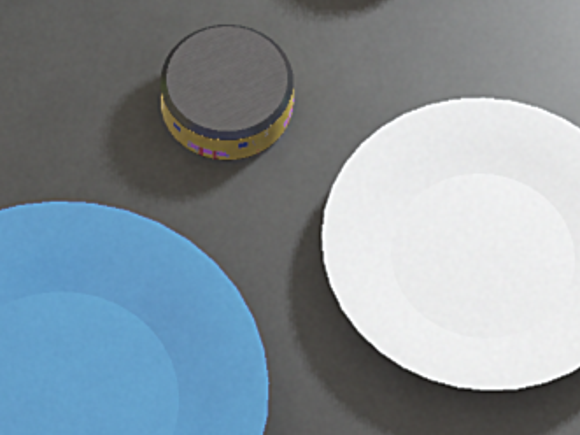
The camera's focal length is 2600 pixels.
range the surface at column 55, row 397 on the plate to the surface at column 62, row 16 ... 0.27 meters
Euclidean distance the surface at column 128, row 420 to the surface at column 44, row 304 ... 0.09 meters
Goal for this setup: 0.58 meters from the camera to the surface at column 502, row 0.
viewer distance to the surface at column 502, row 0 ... 1.73 meters
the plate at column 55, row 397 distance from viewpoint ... 1.58 meters
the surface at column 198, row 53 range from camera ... 1.66 meters
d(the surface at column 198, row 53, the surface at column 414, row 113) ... 0.14 meters
